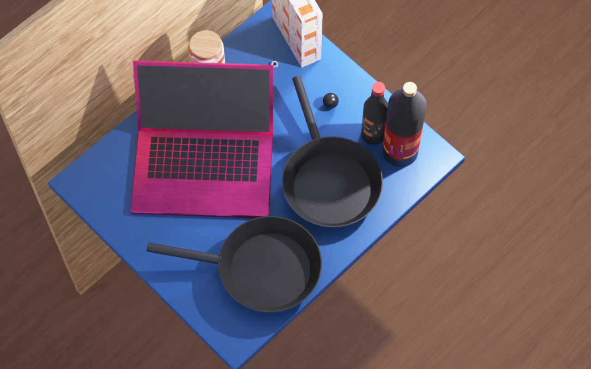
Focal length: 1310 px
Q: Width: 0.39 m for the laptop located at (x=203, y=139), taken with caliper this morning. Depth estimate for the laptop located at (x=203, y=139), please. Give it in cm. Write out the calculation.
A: Actual size = 39.0 cm, as given
Endpoints: (137, 137), (272, 141)
Apparent size = √((272 - 137)² + (141 - 137)²) = 135 px
Depth = focal length × actual size / apparent size = 1310 × 39.0 / 135 = 378.4 cm
